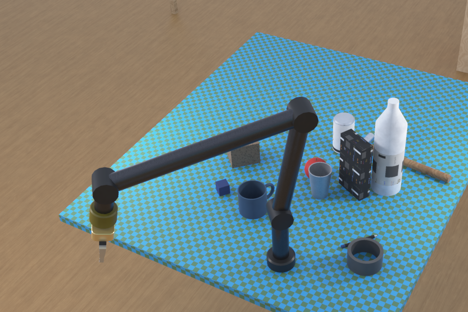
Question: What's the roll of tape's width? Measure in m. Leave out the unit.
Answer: 0.09

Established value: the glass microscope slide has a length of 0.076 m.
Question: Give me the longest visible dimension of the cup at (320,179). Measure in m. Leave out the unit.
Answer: 0.11

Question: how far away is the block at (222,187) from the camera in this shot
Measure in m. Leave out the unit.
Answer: 2.16

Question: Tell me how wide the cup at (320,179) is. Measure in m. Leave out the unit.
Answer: 0.06

